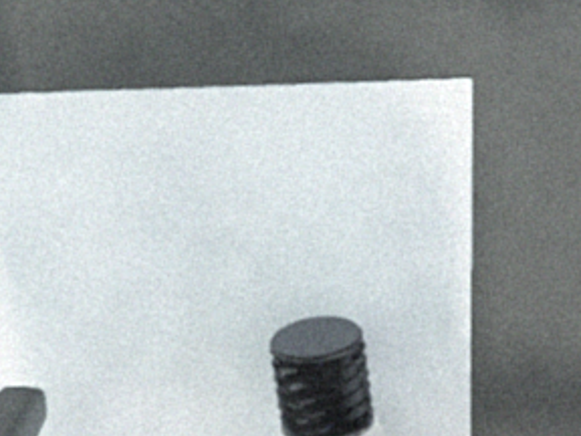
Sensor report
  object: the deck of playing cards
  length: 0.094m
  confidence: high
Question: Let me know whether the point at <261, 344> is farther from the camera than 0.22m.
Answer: no

